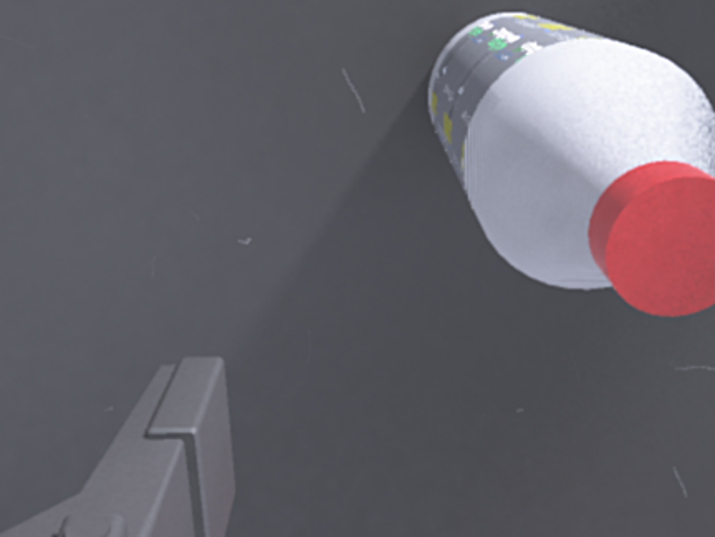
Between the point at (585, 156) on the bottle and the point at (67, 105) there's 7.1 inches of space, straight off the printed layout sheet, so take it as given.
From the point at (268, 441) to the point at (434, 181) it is 4.6 inches.
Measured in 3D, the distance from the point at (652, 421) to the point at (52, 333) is 8.8 inches.
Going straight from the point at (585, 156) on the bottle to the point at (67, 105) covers 7.1 inches.
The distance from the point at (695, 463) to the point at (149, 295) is 8.5 inches.
